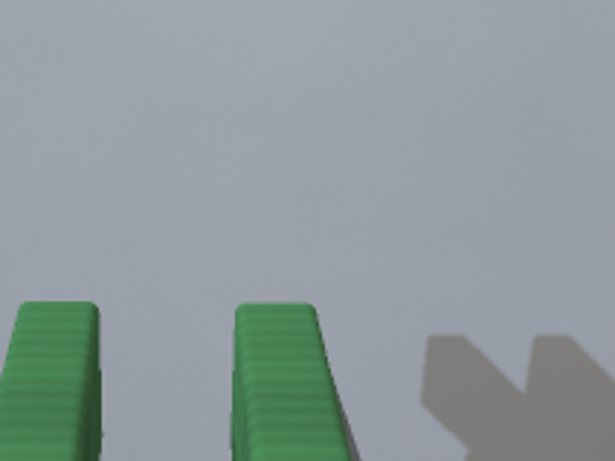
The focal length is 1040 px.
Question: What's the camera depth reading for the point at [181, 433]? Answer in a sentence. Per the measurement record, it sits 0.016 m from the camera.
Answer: Roughly 0.24 m. The 0.016 m figure must have the wrong number or unit.

